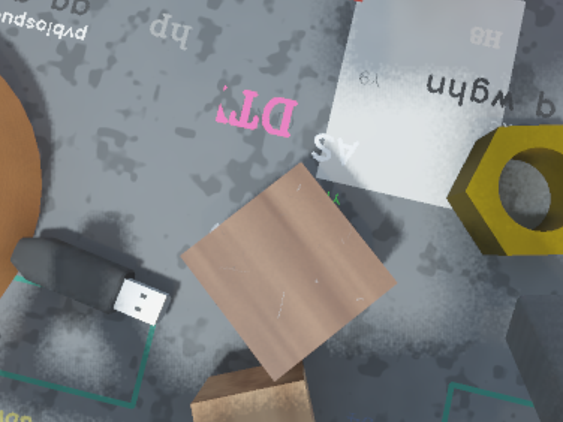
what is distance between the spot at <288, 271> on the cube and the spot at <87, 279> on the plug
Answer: Approximately 5.5 centimetres
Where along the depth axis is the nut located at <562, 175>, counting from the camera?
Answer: Approximately 13.7 centimetres
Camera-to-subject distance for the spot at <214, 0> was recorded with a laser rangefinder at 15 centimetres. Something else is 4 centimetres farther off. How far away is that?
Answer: 19 centimetres
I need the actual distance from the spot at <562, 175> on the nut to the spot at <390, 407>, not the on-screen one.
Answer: Approximately 7.5 centimetres
